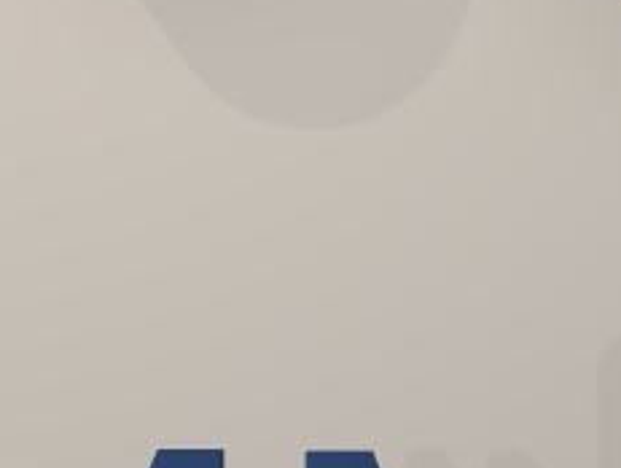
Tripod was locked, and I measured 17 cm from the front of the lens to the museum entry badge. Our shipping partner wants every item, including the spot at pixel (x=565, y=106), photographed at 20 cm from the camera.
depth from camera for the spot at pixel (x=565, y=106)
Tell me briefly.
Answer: Roughly 26.9 cm.
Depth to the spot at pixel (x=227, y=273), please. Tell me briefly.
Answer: Around 27.8 cm.
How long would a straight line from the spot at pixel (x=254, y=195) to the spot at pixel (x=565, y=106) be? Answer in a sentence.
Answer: My estimate is 8.5 cm.
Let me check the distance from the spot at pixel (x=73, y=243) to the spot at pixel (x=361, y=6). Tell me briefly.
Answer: Approximately 9.9 cm.
